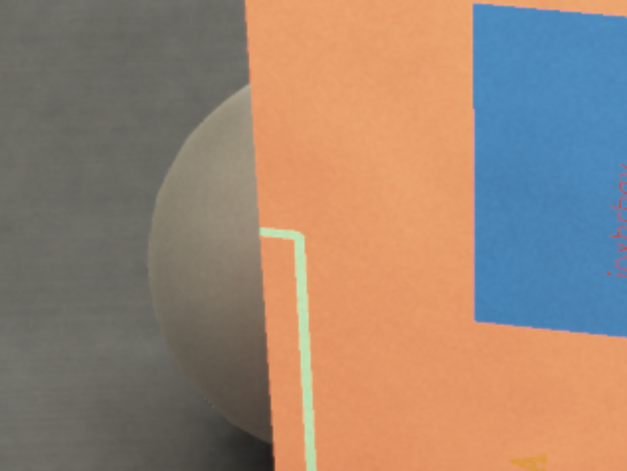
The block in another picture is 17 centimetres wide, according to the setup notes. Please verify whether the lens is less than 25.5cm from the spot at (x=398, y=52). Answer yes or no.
no
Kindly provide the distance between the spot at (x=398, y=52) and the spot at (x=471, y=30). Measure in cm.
A straight line from the spot at (x=398, y=52) to the spot at (x=471, y=30) would be 1cm long.
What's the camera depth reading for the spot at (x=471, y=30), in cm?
The distance from the camera to the spot at (x=471, y=30) is 33cm.
